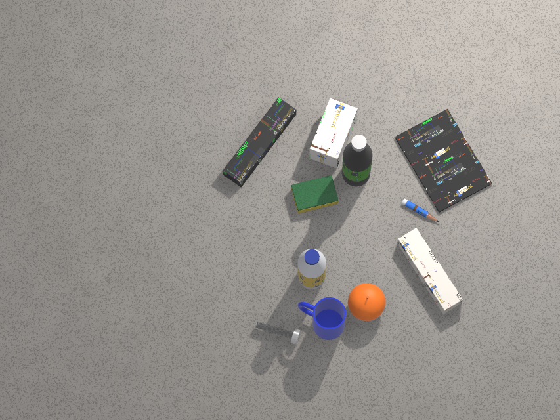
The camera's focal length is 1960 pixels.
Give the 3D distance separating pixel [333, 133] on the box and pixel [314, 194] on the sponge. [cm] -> Close to 13cm.
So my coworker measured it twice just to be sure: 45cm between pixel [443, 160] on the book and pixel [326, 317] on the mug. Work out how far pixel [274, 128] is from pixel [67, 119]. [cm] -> 48cm
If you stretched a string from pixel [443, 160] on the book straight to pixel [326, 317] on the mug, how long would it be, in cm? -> I'll go with the given 45cm.
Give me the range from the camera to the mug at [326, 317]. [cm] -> The depth is 438cm.
